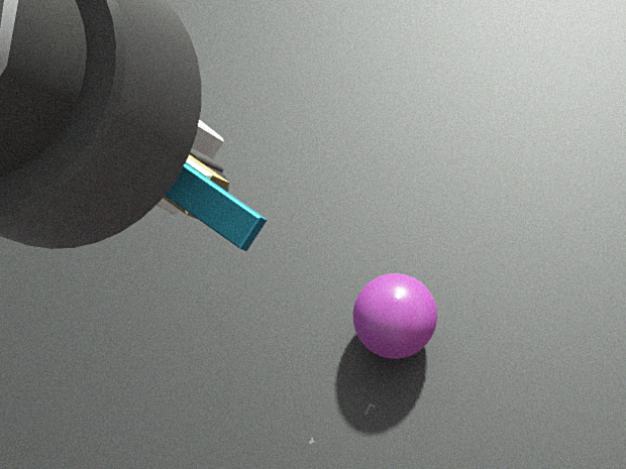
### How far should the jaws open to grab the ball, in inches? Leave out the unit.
1.1

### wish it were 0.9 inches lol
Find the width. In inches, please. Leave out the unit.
1.1

